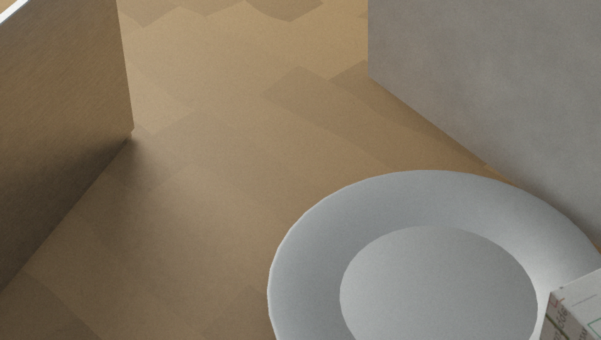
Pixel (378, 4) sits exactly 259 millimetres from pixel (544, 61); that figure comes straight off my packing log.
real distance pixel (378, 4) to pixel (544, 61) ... 259 millimetres
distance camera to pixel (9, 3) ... 1250 millimetres
